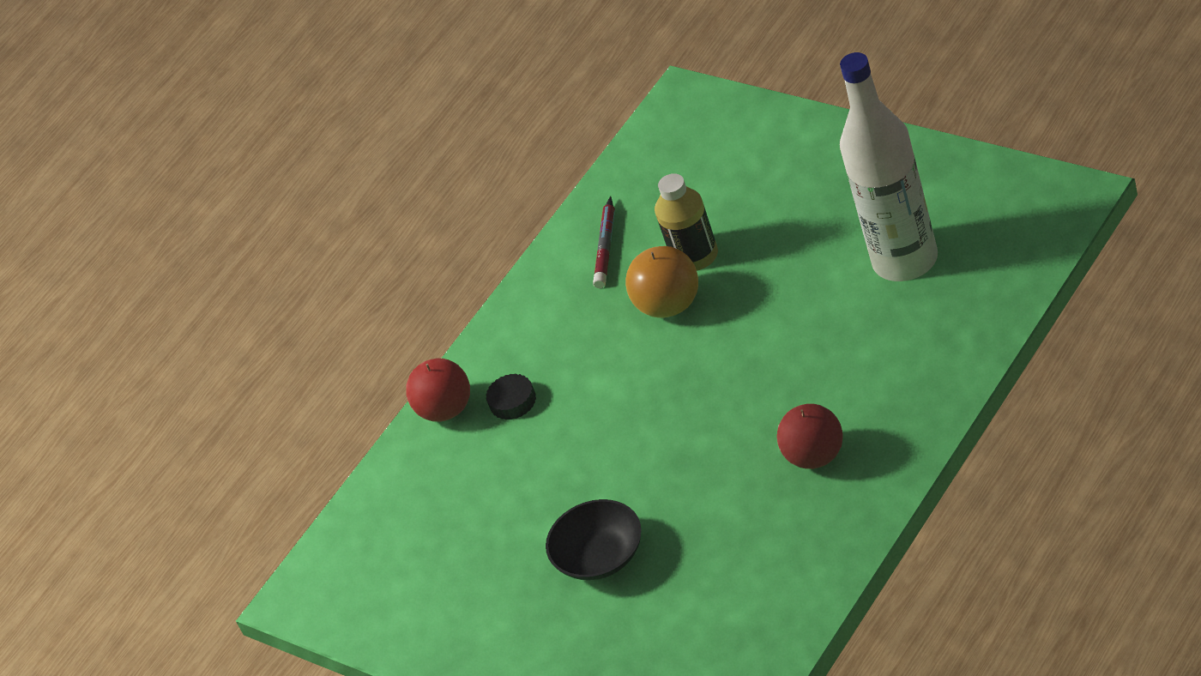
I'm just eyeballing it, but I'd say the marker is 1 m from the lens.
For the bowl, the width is 0.1 m.
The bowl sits 3.2 m from the camera.
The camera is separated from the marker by 3.5 m.
